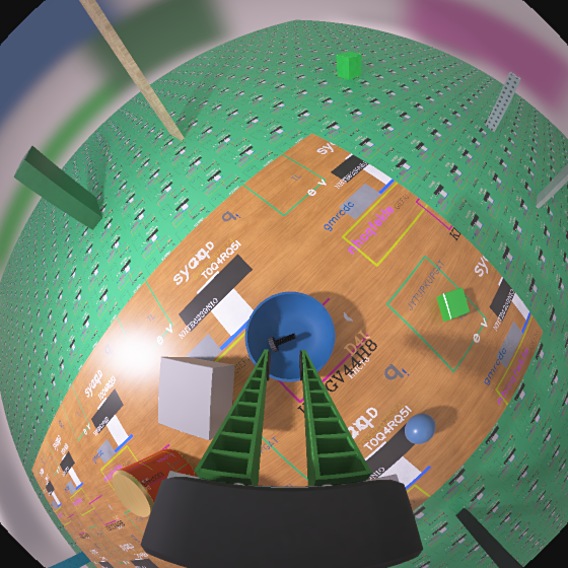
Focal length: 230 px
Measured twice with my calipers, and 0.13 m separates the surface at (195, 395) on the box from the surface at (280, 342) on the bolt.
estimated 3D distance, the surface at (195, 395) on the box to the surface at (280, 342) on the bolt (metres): 0.13
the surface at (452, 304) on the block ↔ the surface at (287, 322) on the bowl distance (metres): 0.239
